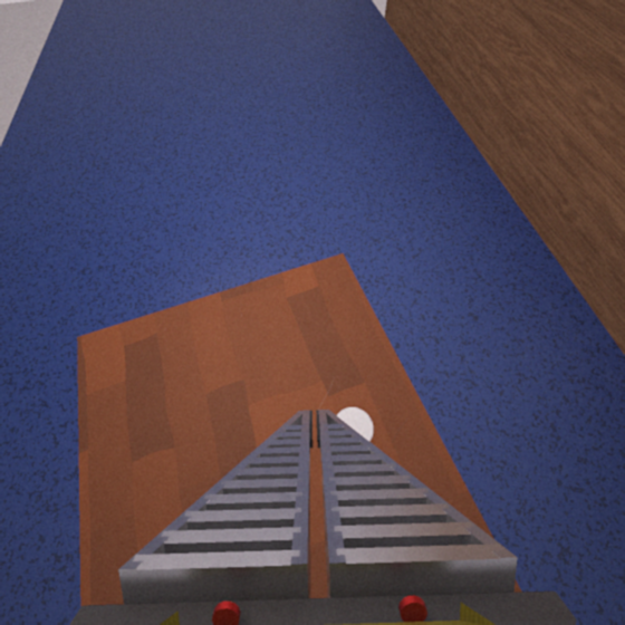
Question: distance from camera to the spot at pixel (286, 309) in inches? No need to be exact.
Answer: 14

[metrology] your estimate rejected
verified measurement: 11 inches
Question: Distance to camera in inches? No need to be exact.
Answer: 11

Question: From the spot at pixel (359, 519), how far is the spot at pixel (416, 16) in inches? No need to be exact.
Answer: 40

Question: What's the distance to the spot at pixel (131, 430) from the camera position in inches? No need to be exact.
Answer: 9

